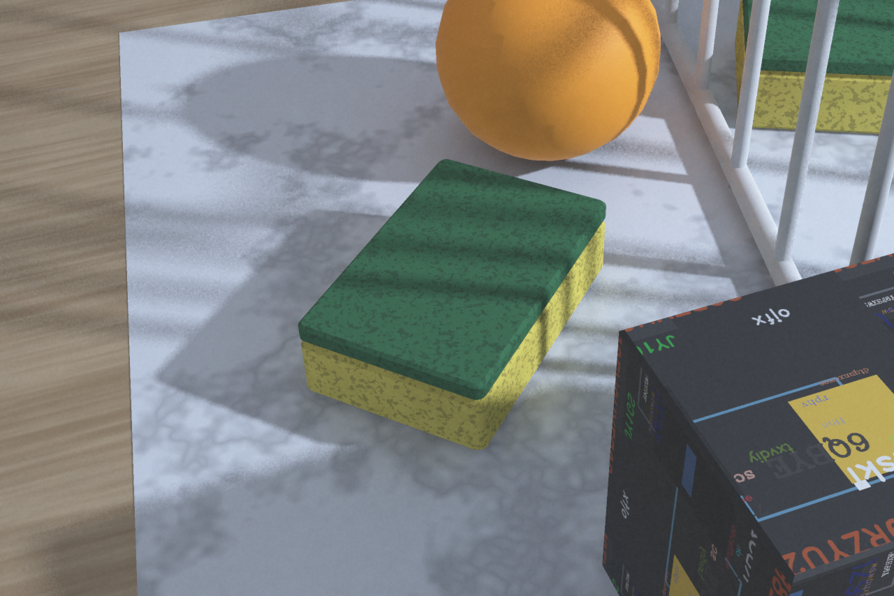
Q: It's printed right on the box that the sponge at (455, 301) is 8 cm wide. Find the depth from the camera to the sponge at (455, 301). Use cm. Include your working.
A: True span ~ 8.0 cm (your figure)
Edge pixels: (370, 240), (546, 353)
Span in pixels = sqrt((546 - 370)**2 + (353 - 240)**2) = 209 px
Focal length ~ 1240 px
Depth = focal length * true span / span in pixels = 1240 * 8.0 / 209 = 47.5 cm
